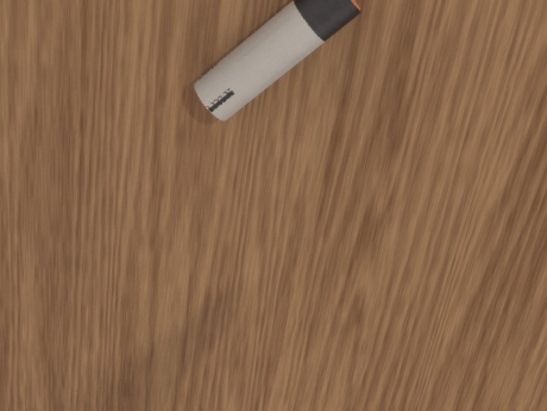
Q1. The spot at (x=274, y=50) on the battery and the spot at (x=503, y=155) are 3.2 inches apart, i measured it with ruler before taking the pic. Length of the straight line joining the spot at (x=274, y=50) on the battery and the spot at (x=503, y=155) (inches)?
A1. 3.2 inches

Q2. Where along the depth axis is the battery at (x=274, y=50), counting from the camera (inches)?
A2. 8.3 inches

